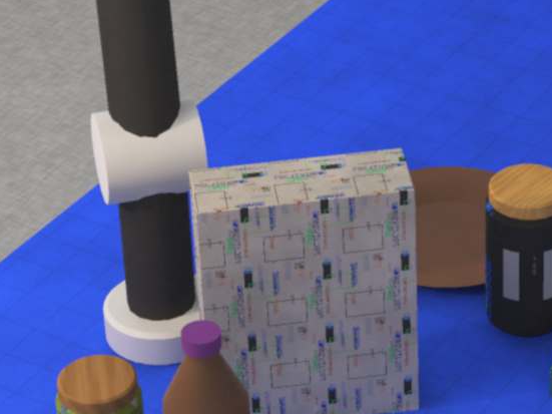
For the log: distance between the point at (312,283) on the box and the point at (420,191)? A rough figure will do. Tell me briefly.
Around 0.4 m.
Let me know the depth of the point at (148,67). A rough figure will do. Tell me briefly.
2.2 m or so.
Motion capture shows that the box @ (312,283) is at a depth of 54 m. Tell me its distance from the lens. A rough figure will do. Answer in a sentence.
About 2.1 m, going by the photo. Is 54 m a typo?
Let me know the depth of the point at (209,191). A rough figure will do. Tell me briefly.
2.1 m.
